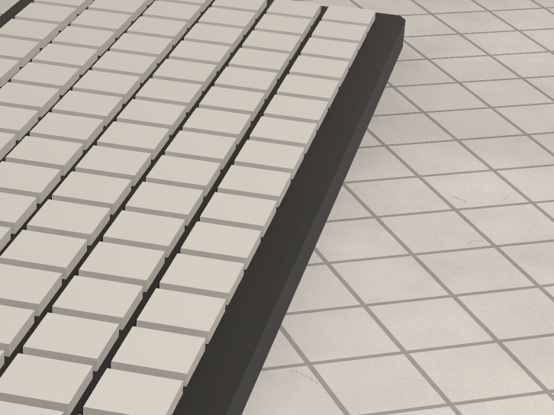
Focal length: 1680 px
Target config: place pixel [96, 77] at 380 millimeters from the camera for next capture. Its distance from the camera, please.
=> 497 millimeters
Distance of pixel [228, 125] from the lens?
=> 469 millimeters
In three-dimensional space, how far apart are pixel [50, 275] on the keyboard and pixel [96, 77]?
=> 132 millimeters
